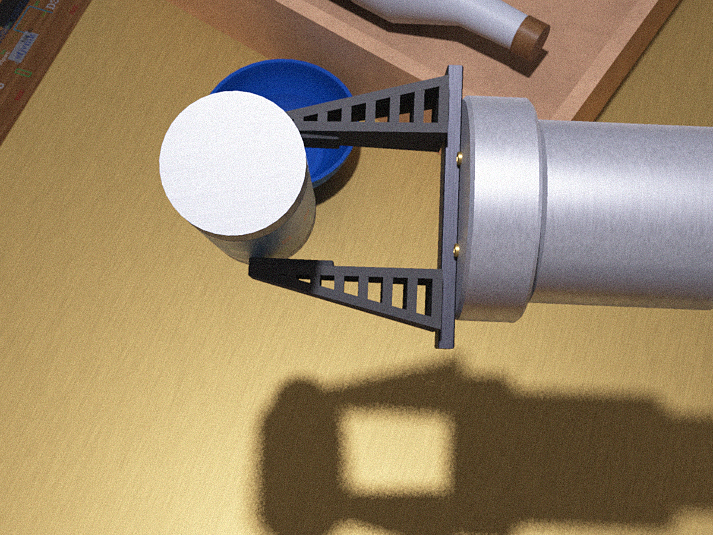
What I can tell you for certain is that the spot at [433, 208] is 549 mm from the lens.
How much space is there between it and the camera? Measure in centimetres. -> 54.9 centimeters
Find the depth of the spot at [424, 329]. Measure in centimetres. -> 28.4 centimeters
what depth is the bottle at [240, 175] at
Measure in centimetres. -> 22.7 centimeters
